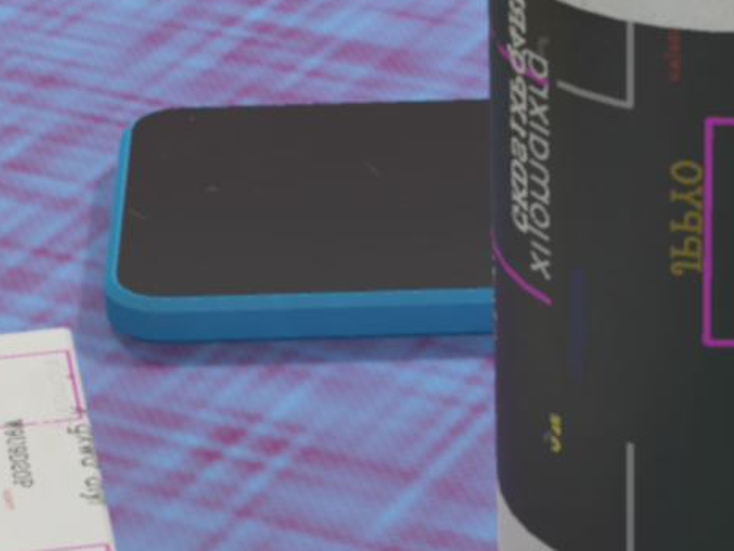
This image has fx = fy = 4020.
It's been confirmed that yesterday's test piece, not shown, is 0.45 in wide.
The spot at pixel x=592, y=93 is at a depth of 18 in.
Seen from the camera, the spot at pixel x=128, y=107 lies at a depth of 28 in.
